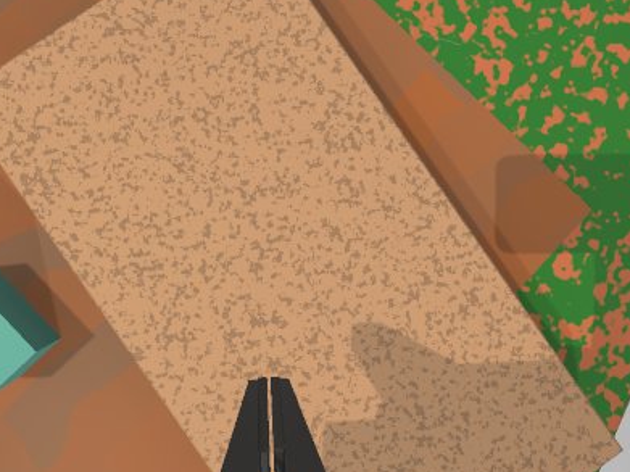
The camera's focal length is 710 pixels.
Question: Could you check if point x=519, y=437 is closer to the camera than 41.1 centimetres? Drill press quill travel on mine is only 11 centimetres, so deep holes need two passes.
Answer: Yes

